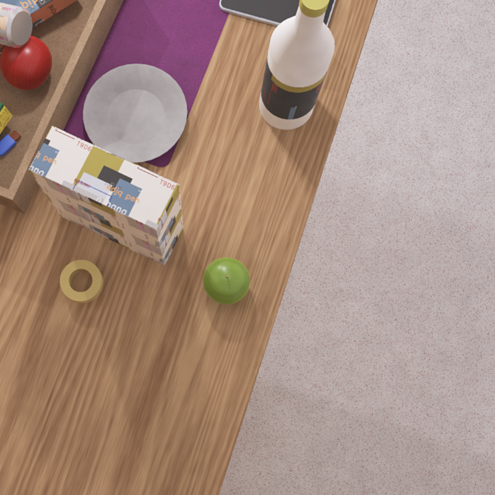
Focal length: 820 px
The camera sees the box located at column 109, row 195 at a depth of 92 cm.
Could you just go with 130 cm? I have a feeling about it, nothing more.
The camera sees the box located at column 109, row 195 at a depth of 92 cm.
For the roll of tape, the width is 5.8 cm.
